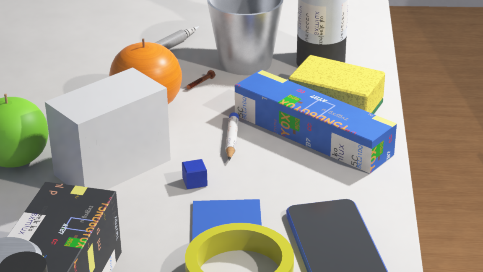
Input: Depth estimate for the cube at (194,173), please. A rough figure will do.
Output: 104 cm.
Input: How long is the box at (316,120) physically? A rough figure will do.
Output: 19 cm.
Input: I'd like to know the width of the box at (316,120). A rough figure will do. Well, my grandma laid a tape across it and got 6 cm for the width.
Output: 6 cm.
